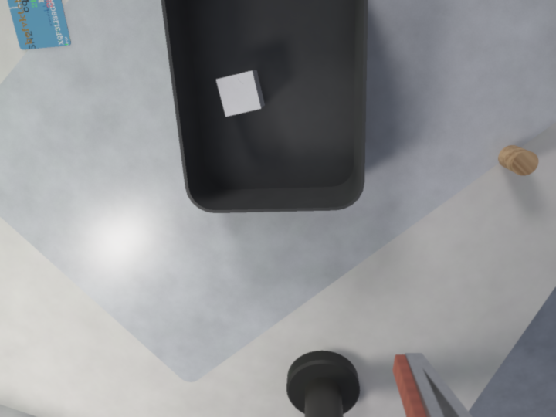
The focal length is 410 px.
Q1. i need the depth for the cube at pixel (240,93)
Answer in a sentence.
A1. The cube at pixel (240,93) has a depth from the camera of 378 millimeters.

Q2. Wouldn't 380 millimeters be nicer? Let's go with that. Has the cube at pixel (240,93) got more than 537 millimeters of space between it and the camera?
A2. No

